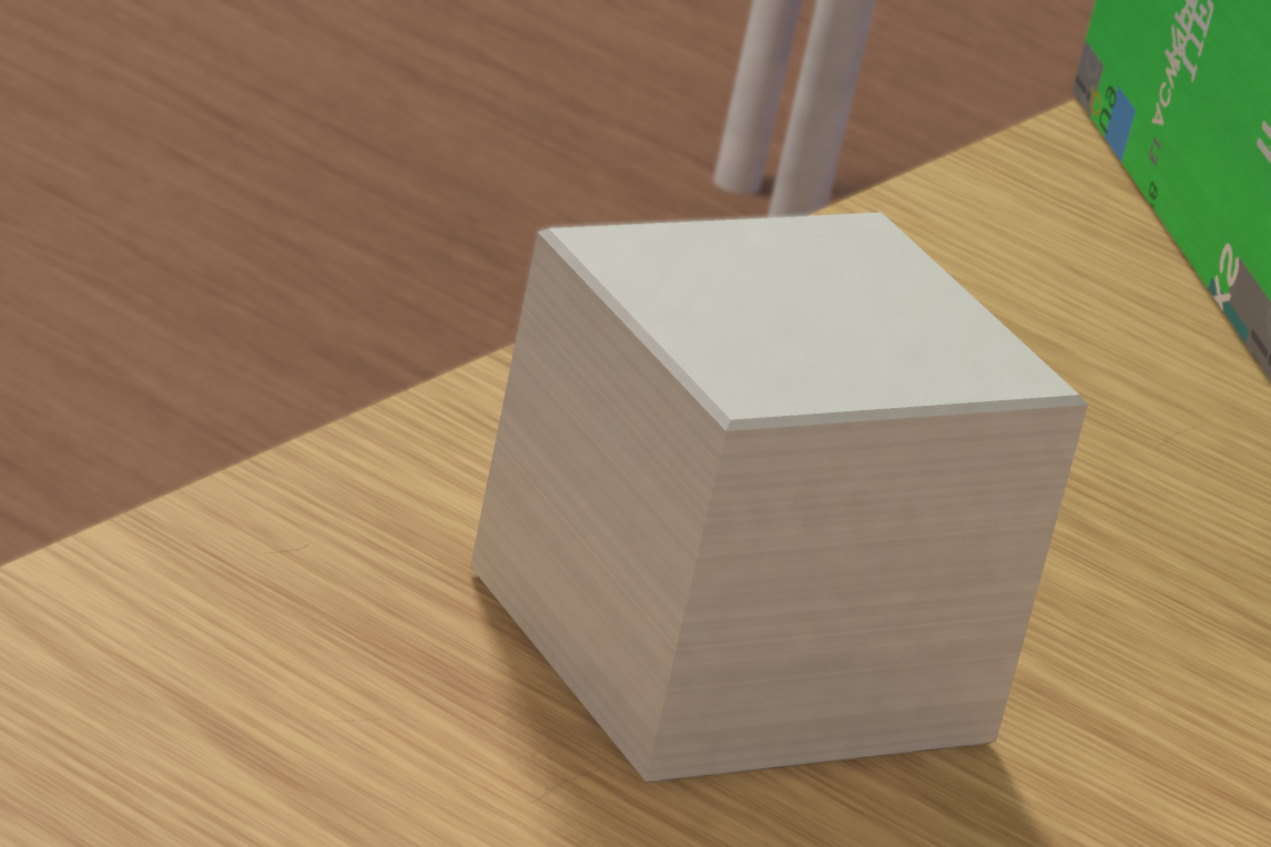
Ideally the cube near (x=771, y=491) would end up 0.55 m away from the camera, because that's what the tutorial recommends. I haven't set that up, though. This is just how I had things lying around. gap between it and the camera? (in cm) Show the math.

Actual size ≈ 7.3 cm
Edge pixels: (494, 443), (1046, 554)
Size in pixels = √((1046 − 494)² + (554 − 443)²) = 563 px
Focal length ≈ 4340 px
Depth = focal length × actual size / size in pixels = 4340 × 7.3 / 563 = 56.3 cm
